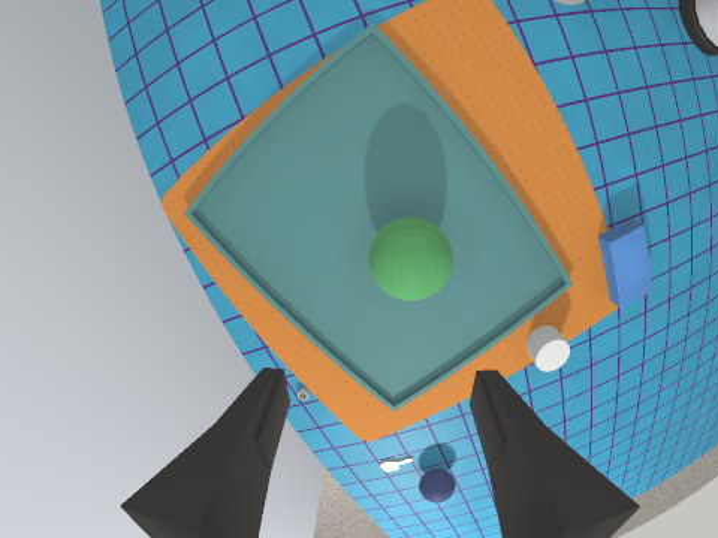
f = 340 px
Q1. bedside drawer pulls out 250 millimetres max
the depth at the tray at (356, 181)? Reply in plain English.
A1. About 285 millimetres.

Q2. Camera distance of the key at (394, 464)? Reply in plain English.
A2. 410 millimetres or so.

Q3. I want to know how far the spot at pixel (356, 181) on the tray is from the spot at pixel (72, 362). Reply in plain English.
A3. I'd say 511 millimetres.

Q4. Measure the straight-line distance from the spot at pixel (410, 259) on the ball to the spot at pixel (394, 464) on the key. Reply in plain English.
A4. Roughly 319 millimetres in a straight line.

